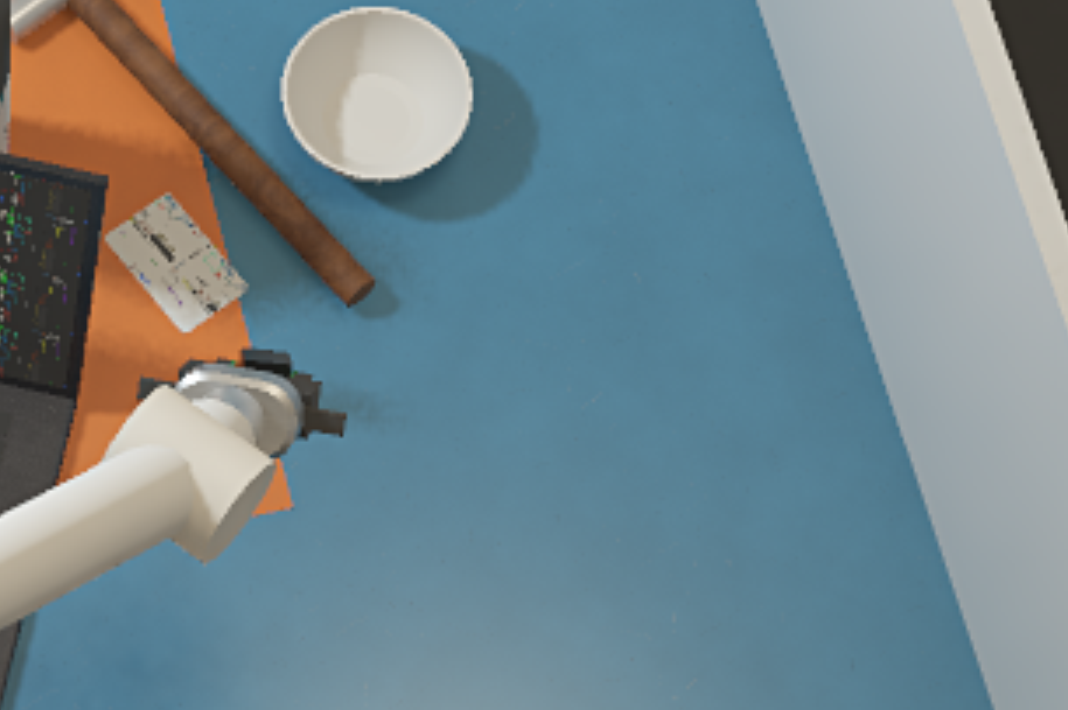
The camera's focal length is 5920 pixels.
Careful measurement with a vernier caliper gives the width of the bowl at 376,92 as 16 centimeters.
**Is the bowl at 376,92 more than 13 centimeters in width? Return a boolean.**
True

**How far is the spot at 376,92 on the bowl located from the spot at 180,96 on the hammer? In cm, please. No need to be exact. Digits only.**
18

